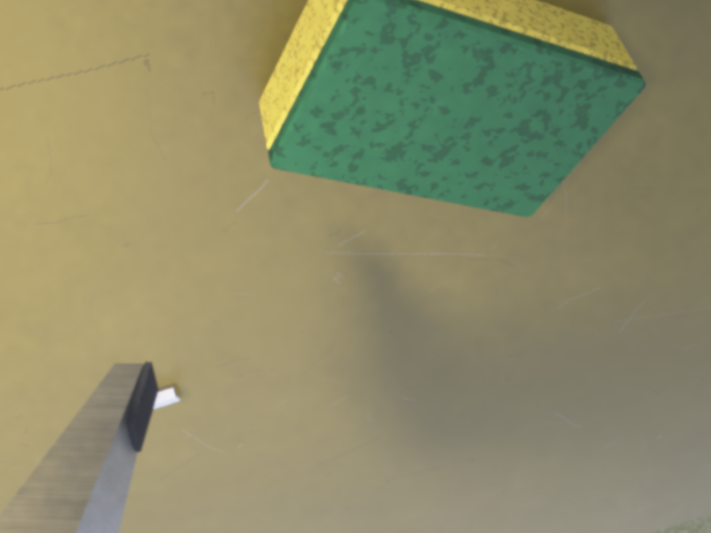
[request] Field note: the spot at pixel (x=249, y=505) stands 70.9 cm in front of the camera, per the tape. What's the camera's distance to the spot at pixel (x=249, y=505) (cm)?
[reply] 70.9
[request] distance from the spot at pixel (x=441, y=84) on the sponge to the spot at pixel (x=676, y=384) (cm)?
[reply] 46.3
